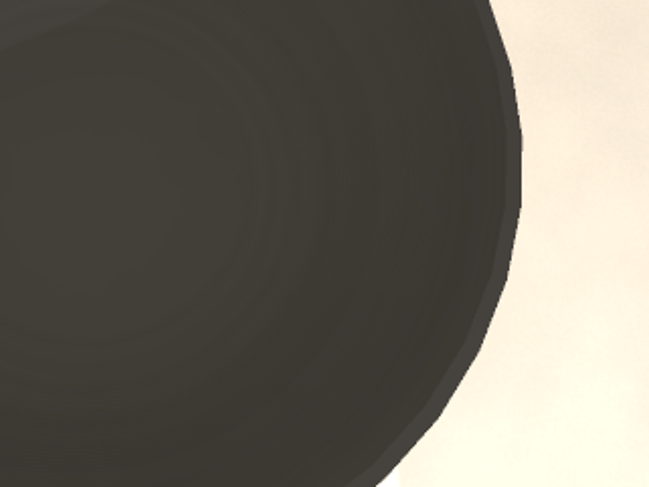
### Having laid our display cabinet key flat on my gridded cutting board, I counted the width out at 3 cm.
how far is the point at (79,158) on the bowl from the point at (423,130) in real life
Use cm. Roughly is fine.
approx. 7 cm

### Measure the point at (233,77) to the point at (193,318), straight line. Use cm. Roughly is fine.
approx. 5 cm

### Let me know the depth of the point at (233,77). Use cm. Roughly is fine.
approx. 23 cm

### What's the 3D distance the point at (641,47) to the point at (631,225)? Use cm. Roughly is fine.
approx. 5 cm

